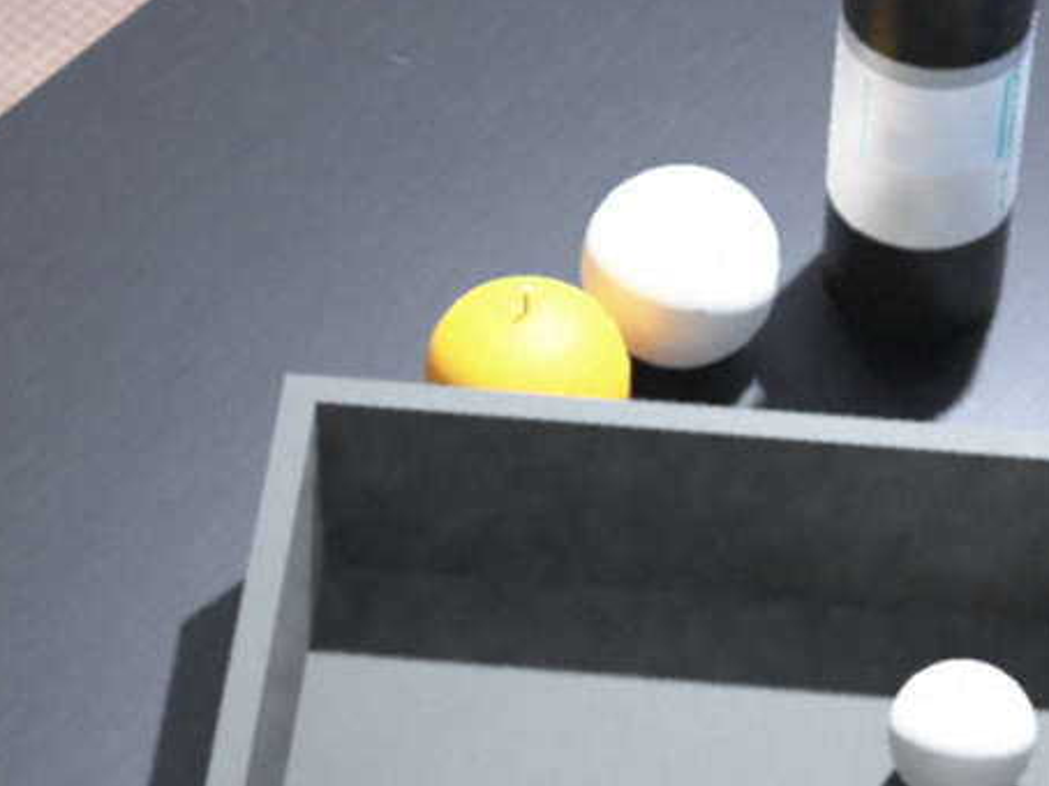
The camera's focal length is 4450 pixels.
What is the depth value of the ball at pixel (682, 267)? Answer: 1.38 metres
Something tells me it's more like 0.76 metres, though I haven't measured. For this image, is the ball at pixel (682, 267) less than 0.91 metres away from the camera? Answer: nope
